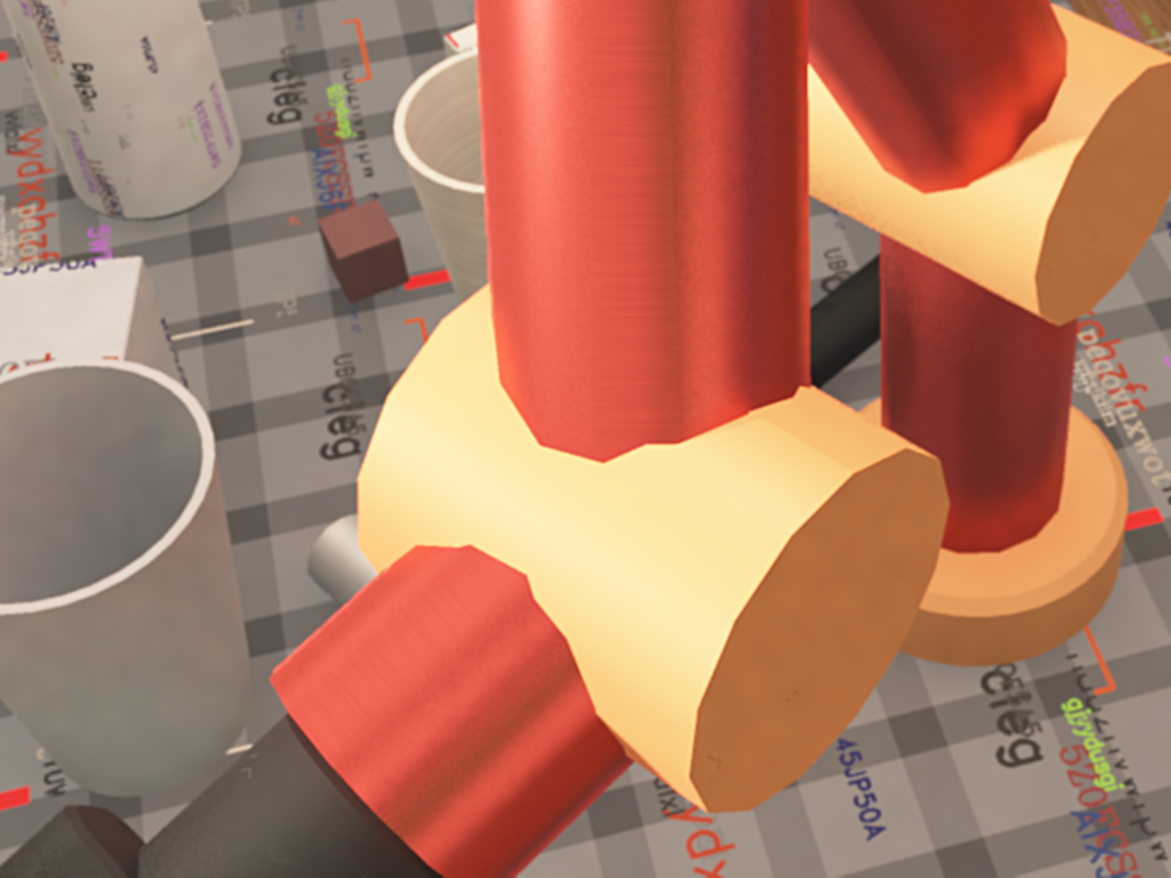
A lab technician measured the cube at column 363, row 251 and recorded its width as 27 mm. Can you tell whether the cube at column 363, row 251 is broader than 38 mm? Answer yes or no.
no

